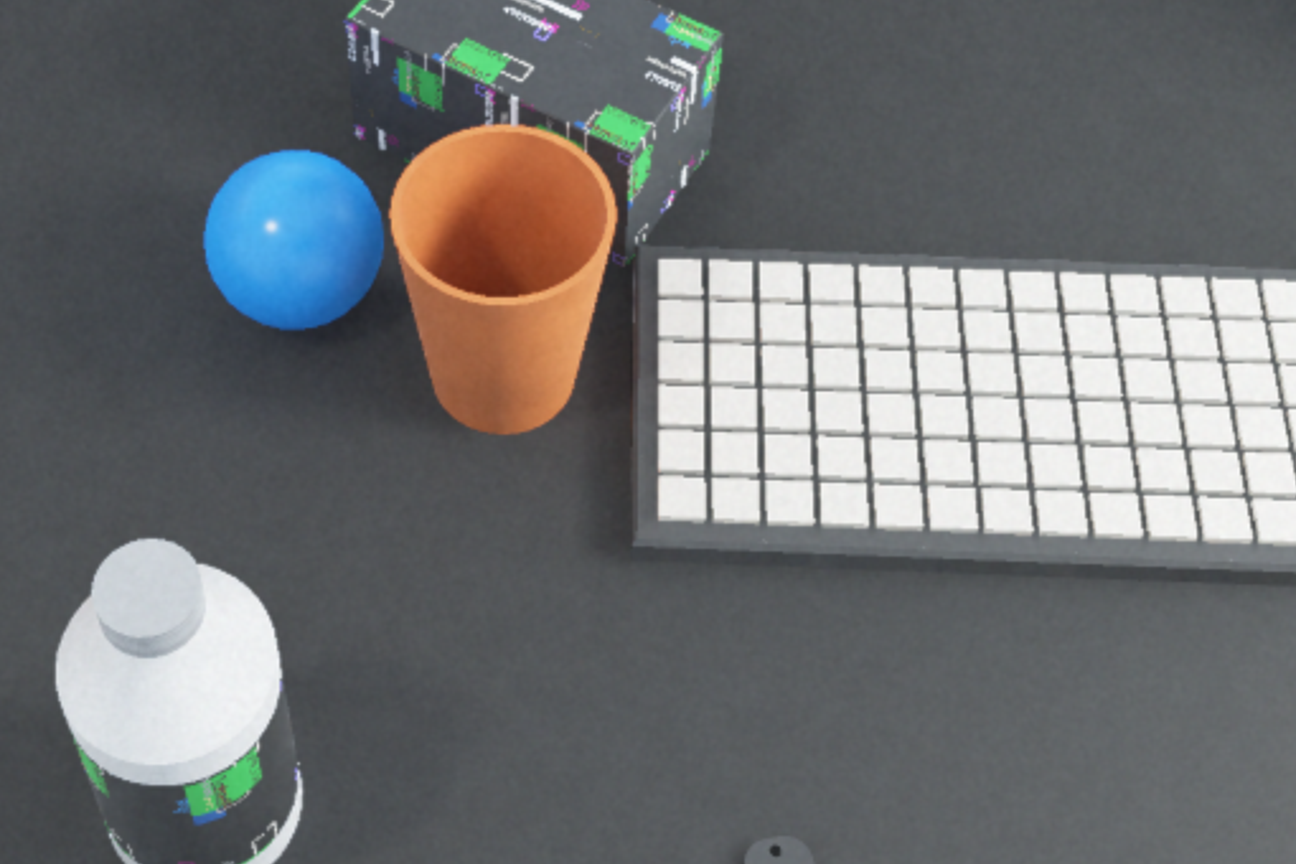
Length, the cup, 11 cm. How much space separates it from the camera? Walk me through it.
Actual size ≈ 11.0 cm (given)
Opposite edges: (503, 125), (503, 433)
Apparent size = 433 − 125 = 308 px
Focal length ≈ 2200 px
Distance from the camera = focal length × actual size ÷ apparent size = 2200 × 11.0 ÷ 308 = 78.6 cm
